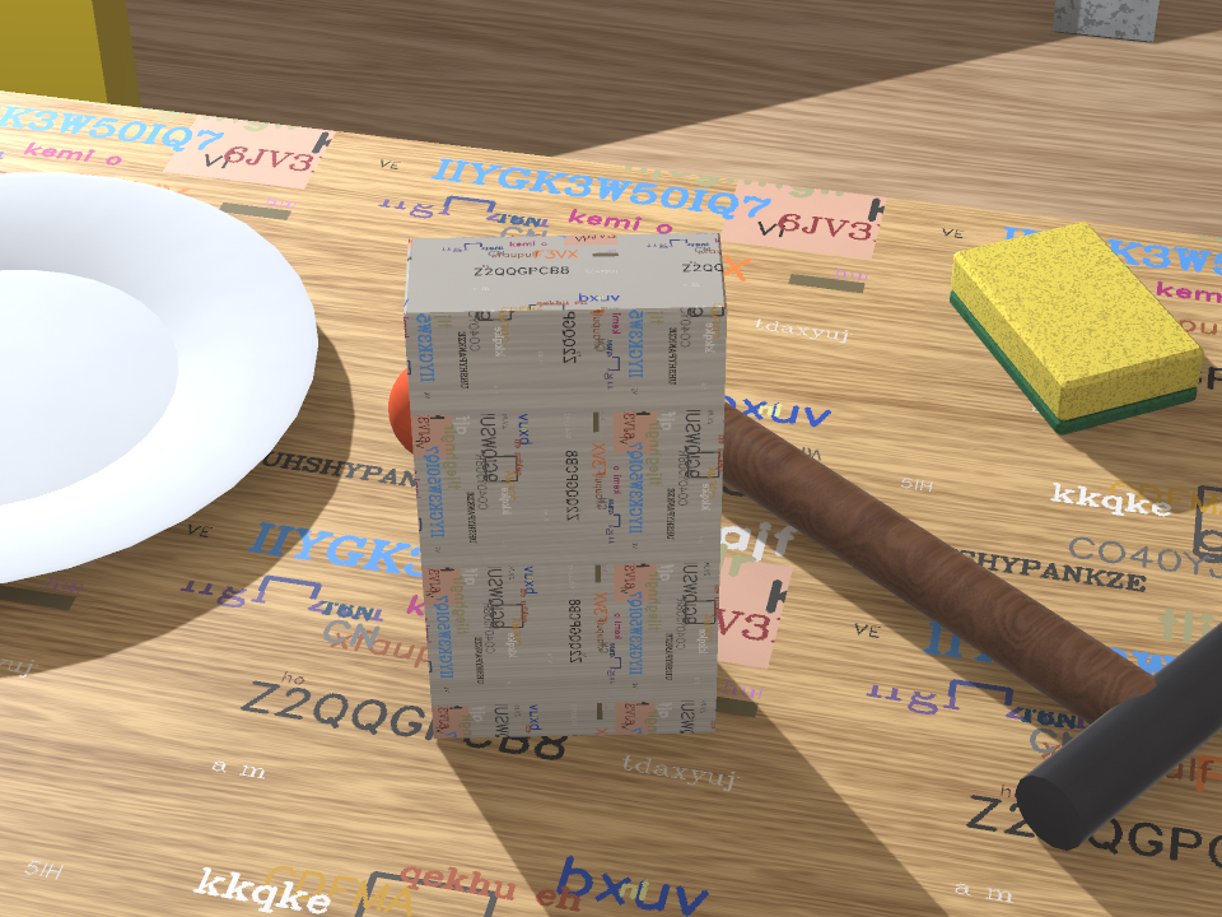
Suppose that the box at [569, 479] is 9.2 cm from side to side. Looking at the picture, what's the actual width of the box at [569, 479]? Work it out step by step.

Actual span ~ 9.2 cm, as given
Answer: 9.2 cm
